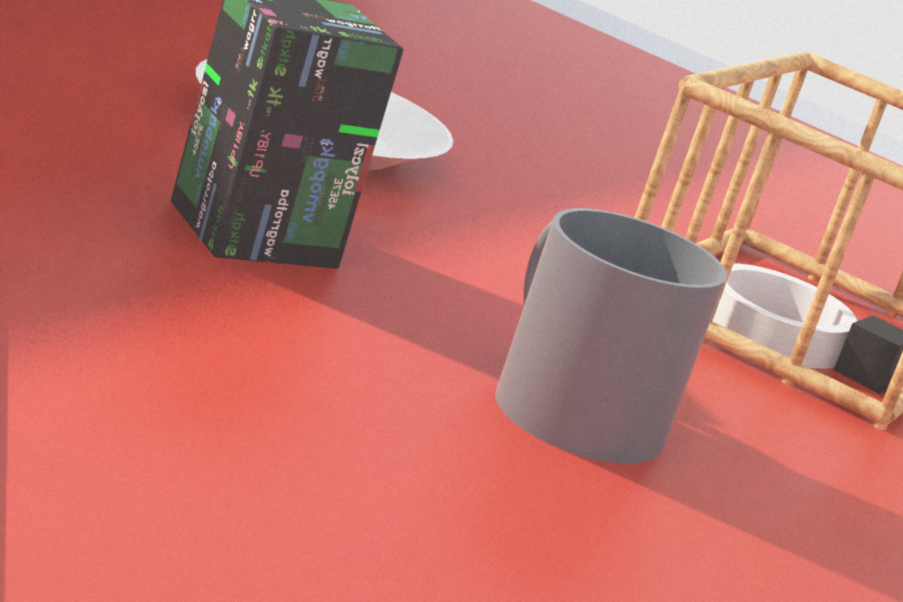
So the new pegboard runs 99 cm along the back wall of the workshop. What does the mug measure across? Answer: 8.6 cm
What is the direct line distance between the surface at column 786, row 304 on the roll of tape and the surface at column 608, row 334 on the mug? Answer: 33.1 cm
